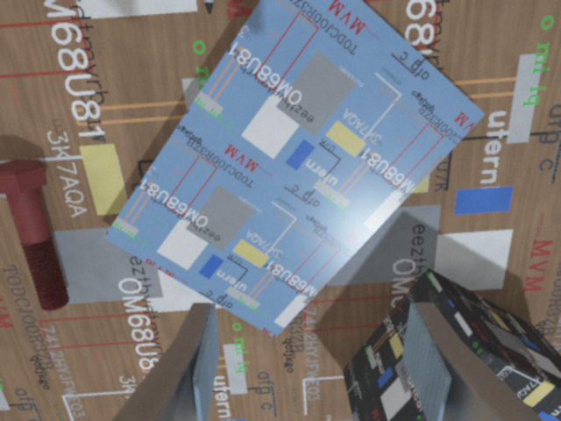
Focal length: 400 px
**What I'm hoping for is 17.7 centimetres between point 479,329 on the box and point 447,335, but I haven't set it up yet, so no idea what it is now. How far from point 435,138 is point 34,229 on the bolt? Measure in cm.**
27.5

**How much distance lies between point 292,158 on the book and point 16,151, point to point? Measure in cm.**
18.9

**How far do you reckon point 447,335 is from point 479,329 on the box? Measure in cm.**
17.9

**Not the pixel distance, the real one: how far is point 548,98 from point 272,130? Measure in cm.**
18.7

